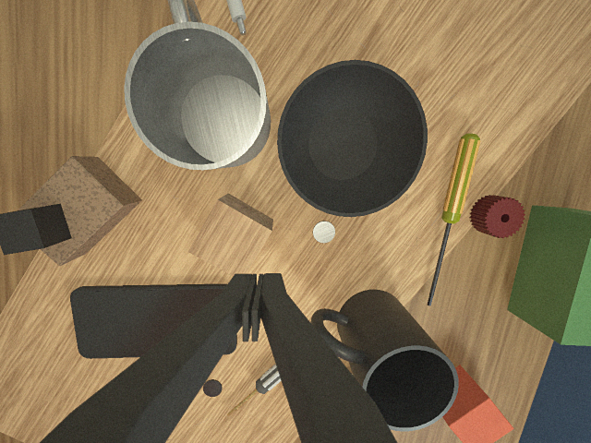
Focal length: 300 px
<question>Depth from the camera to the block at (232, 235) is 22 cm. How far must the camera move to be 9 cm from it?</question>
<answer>13 cm.</answer>
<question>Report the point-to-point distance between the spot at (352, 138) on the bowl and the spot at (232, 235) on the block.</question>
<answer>12.9 cm.</answer>
